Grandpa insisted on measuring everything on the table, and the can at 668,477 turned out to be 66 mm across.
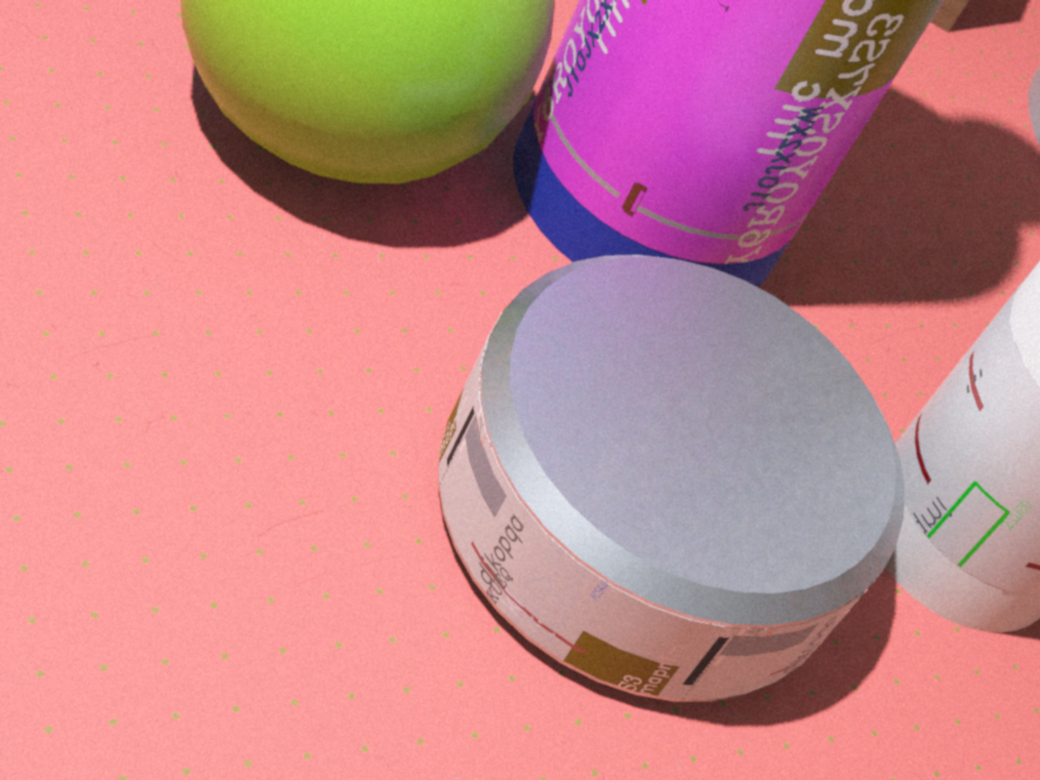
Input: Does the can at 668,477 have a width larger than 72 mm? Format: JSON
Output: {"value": false}
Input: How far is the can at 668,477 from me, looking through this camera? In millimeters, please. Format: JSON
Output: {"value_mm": 256}
